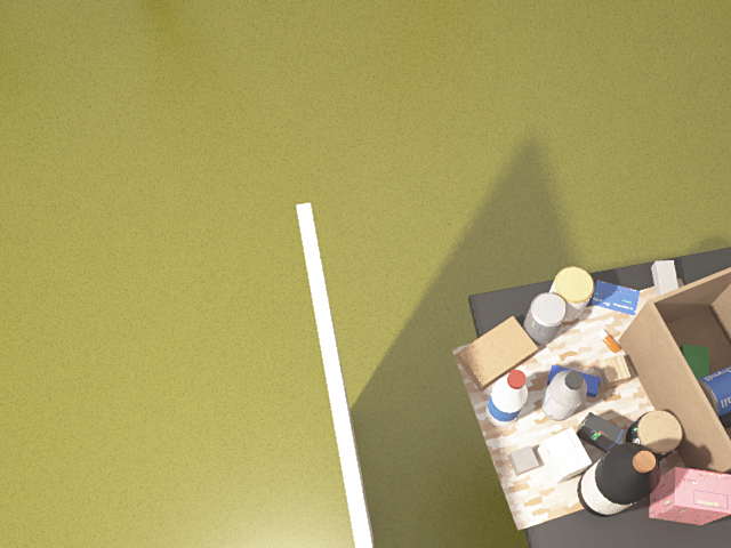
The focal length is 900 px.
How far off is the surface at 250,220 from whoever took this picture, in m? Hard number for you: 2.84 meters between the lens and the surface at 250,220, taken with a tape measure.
2.84 meters
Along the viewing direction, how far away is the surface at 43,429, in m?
2.61 meters
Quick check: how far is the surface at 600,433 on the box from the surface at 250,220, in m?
1.54 meters
